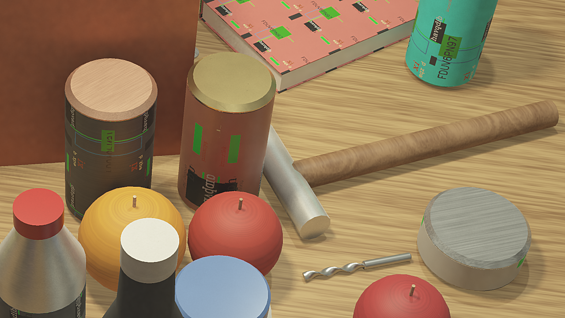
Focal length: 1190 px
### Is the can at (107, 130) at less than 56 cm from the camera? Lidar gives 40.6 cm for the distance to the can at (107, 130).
Yes.

